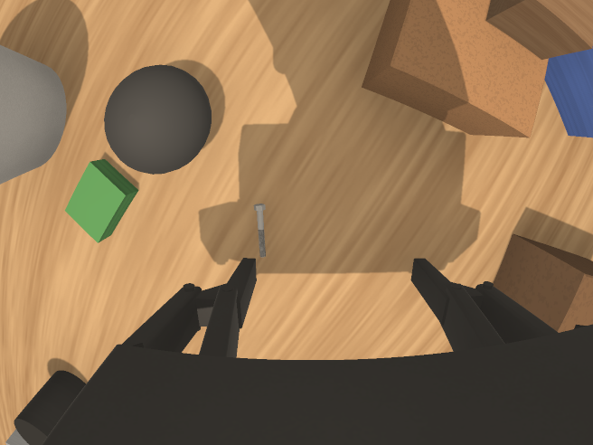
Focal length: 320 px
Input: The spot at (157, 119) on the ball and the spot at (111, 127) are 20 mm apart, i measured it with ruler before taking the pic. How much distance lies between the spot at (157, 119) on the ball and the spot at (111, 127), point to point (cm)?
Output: 2 centimeters
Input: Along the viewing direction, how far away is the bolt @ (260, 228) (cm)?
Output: 15.3 centimeters
